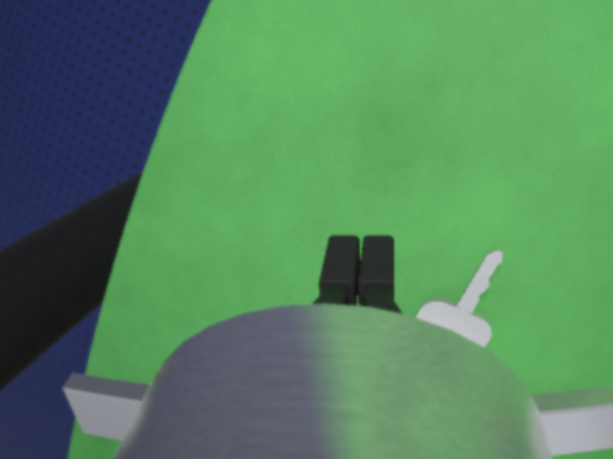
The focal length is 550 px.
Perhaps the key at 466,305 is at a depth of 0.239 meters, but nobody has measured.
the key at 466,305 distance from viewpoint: 0.18 meters.
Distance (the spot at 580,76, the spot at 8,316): 0.389 meters.
